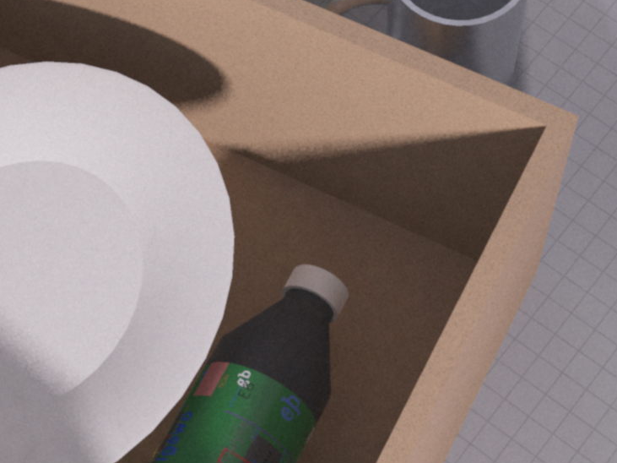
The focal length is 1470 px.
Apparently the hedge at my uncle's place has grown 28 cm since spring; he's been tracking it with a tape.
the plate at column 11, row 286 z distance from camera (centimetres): 68
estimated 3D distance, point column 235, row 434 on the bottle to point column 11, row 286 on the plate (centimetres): 13
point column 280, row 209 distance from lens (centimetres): 80
